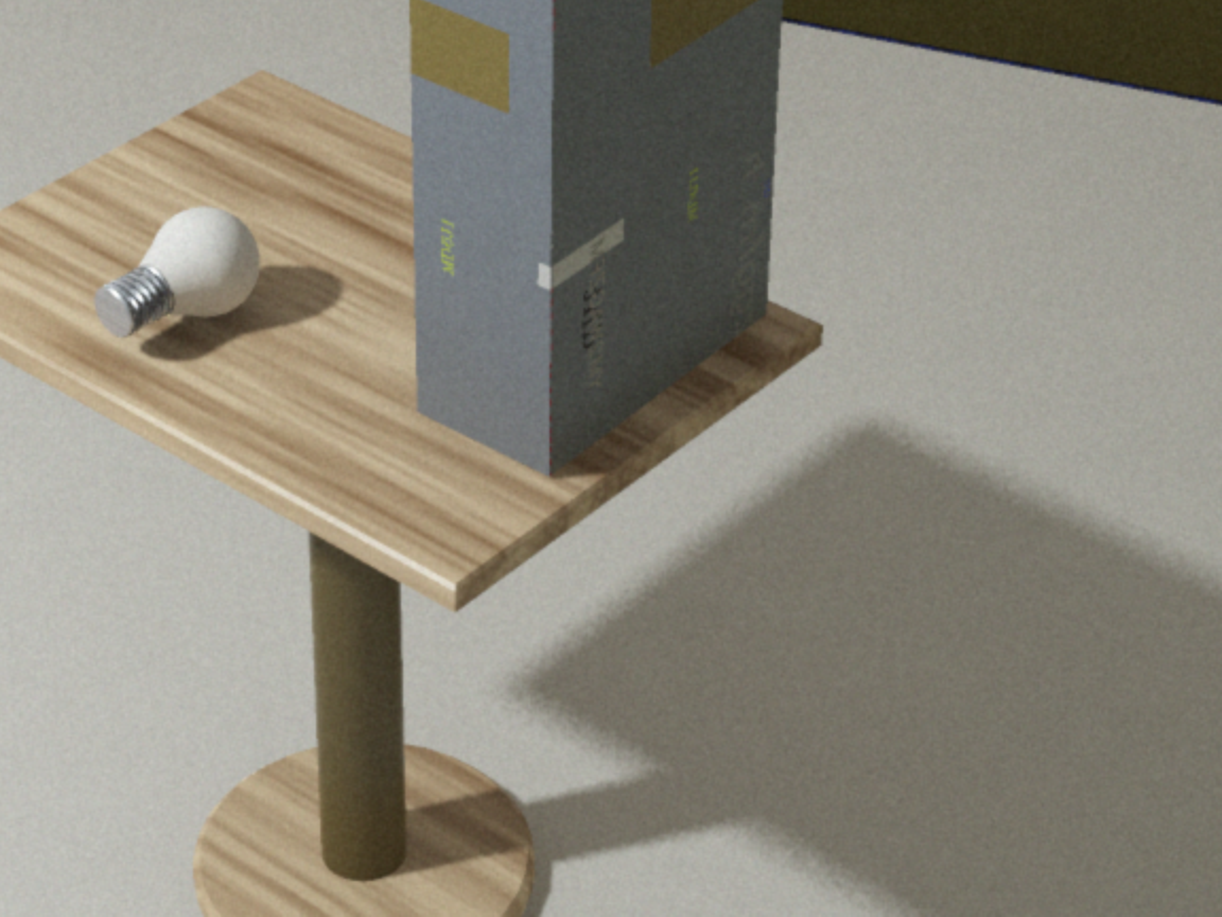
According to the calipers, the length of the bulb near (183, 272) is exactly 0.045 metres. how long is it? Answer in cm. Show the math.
Actual span = 4.5 cm (from the question)
So the length is 4.5 cm.
